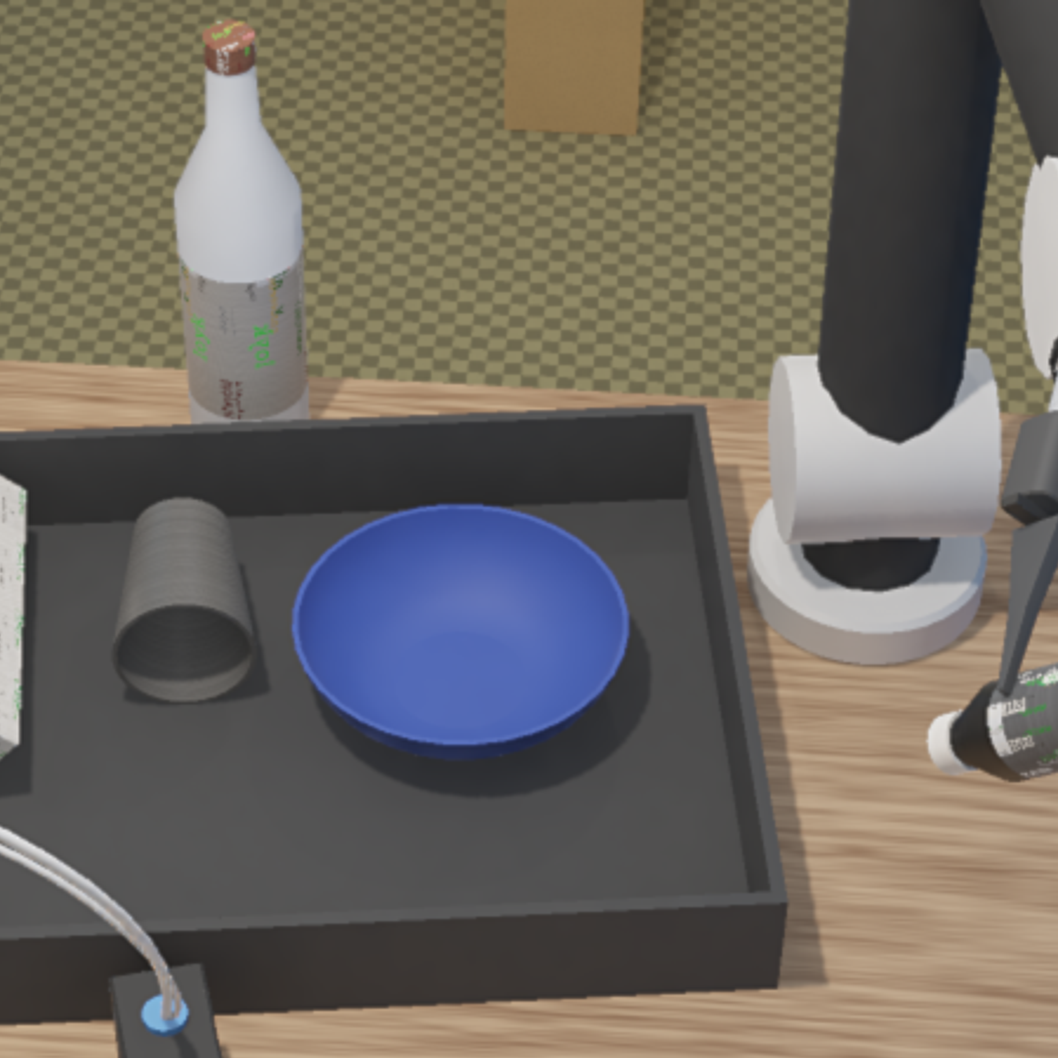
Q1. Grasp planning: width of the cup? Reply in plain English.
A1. 0.07 m

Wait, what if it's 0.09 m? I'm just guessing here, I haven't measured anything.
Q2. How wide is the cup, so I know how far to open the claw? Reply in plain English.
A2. Something like 0.07 m.

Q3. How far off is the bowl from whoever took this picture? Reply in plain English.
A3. Around 2.05 m.

